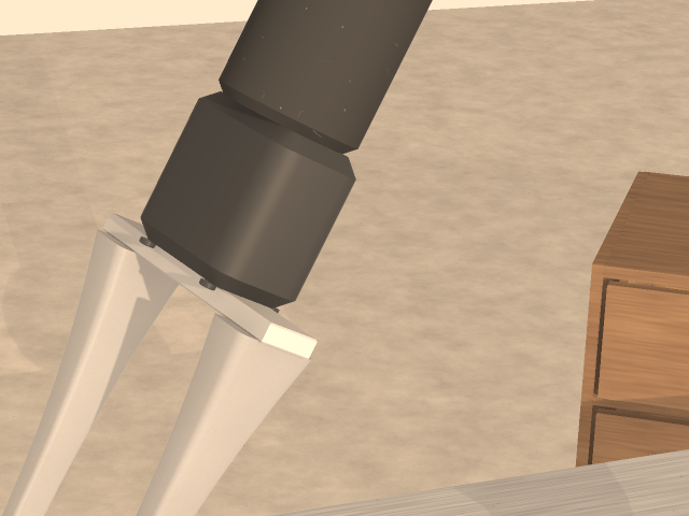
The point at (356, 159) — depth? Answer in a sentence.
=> The distance between the lens and the point at (356, 159) is 4130 mm.
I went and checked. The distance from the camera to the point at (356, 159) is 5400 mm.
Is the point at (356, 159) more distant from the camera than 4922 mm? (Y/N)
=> Y
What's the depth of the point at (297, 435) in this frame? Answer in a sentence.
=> Relative to the camera, the point at (297, 435) sits at a depth of 3768 mm.
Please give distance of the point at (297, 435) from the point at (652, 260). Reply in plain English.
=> Straight-line distance, the point at (297, 435) to the point at (652, 260): 1510 mm.
